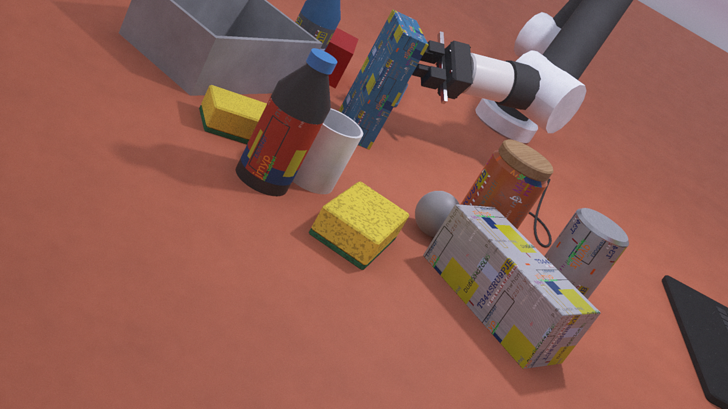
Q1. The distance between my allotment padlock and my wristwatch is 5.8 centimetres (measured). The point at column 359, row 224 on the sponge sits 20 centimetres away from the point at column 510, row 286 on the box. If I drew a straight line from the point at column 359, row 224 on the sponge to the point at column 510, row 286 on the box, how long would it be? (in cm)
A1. 20

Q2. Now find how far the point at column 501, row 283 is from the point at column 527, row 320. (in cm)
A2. 5.7

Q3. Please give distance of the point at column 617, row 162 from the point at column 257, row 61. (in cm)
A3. 109.5

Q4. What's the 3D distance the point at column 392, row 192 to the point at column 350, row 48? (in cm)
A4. 36.7

